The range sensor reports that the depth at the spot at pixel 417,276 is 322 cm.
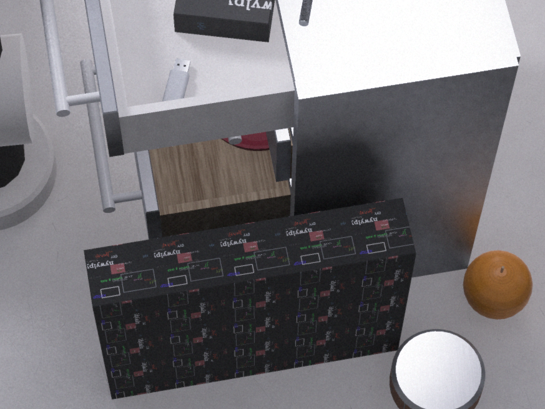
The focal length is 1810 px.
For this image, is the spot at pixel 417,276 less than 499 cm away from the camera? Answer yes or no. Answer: Yes.
